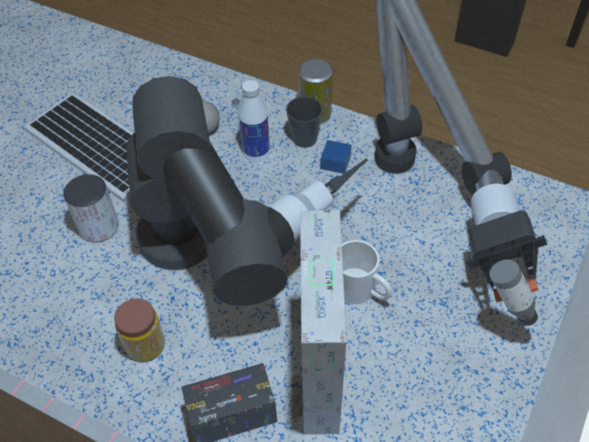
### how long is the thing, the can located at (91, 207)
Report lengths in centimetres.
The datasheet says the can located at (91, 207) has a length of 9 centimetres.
9 centimetres

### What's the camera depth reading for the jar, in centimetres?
81.2 centimetres

